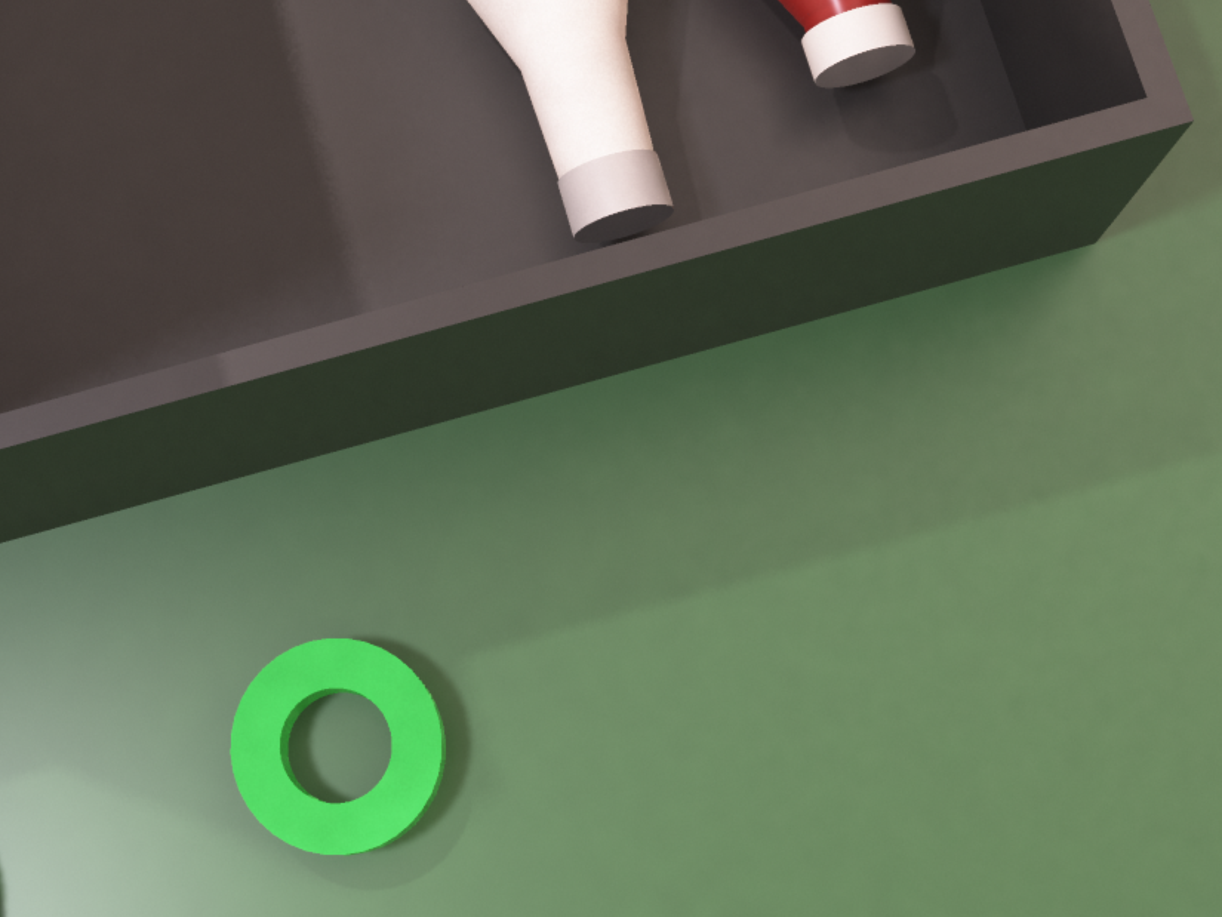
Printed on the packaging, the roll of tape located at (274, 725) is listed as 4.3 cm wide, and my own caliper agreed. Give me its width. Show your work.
Actual size = 4.3 cm (your figure)
There's nothing to calculate: the width is 4.3 cm.
